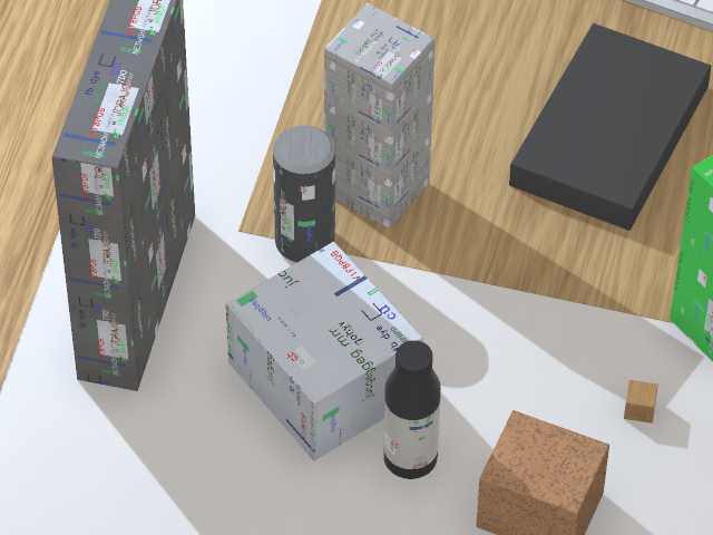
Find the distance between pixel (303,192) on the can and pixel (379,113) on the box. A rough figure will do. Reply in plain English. Just about 0.1 m.
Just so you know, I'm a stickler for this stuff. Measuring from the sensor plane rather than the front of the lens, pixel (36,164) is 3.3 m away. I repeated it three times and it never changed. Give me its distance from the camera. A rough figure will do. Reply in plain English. I'll go with the given 3.3 m.
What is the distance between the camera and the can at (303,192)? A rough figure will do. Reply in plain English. It's 2.4 m away.
